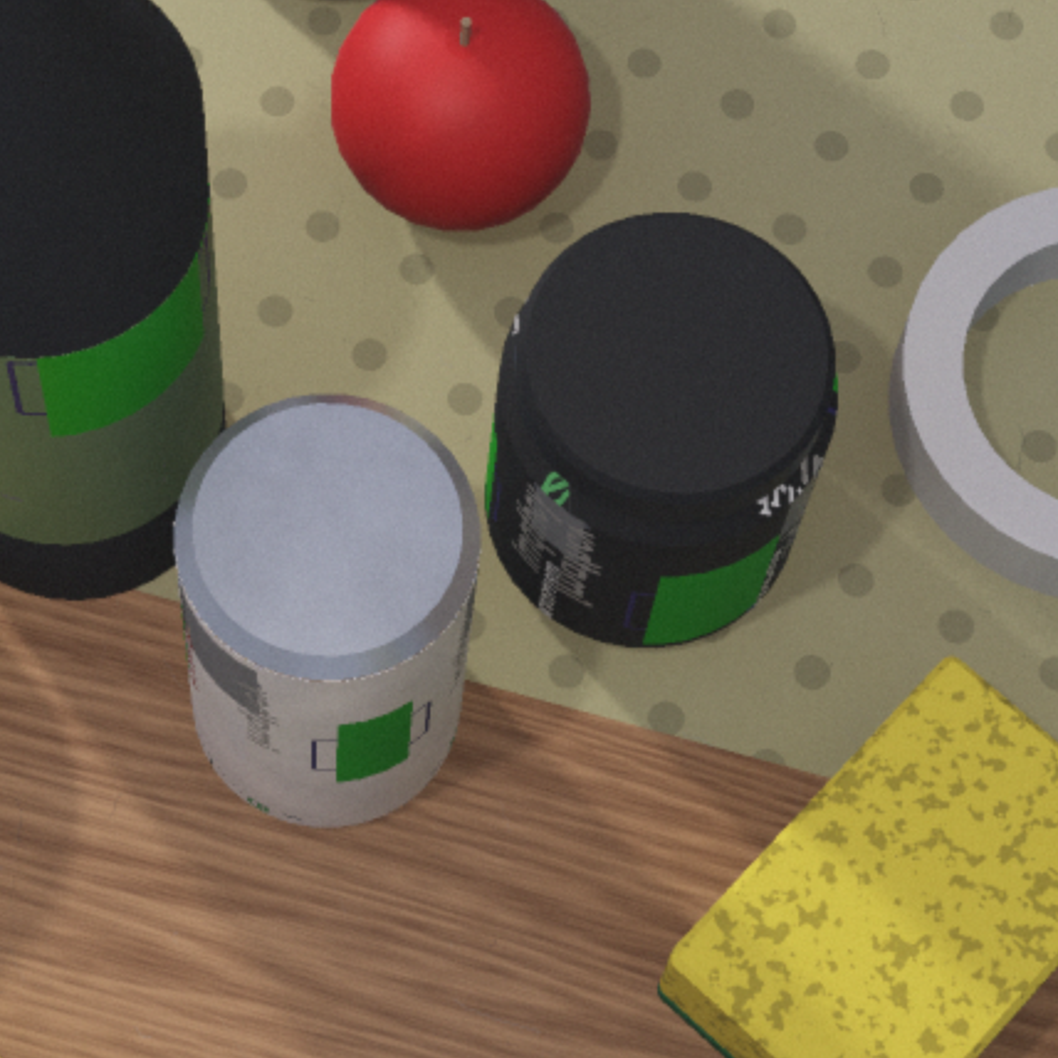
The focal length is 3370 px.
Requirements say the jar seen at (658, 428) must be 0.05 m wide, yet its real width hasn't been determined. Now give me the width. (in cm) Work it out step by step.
Distance ≈ 77.7 cm
Opposite edges: (501, 378), (815, 482)
Apparent size = √((815 − 501)² + (482 − 378)²) = 331 px
Physical size = distance × apparent size ÷ focal length = 77.7 × 331 ÷ 3370 = 7.6 cm
